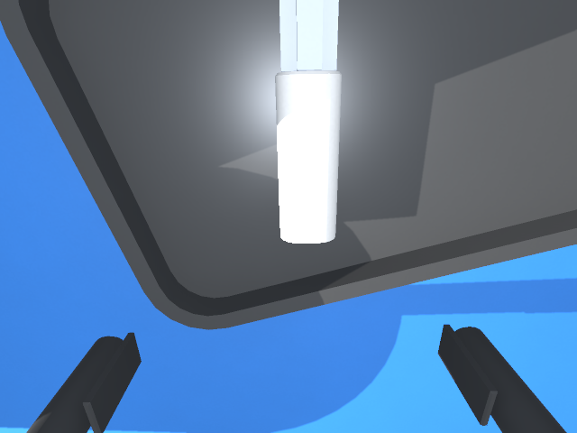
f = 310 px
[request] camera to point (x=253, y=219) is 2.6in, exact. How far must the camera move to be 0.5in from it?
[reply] That comes to 2.1in.
